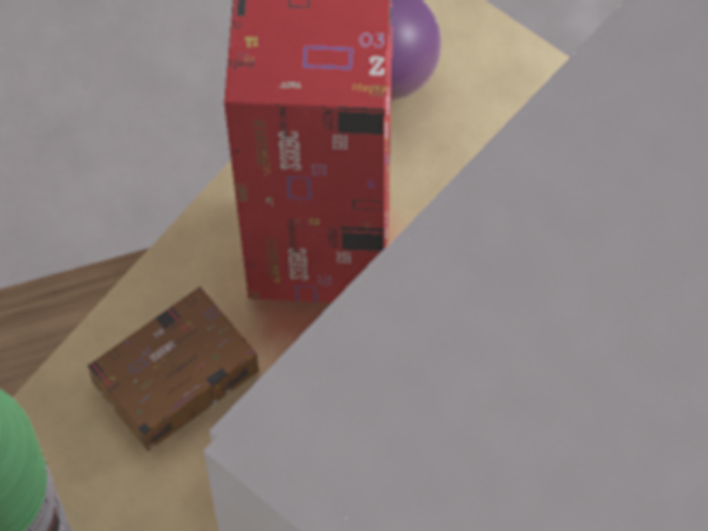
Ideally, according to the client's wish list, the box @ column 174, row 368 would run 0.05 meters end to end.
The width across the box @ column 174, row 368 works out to 0.06 meters.
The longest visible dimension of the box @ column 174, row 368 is 0.08 meters.
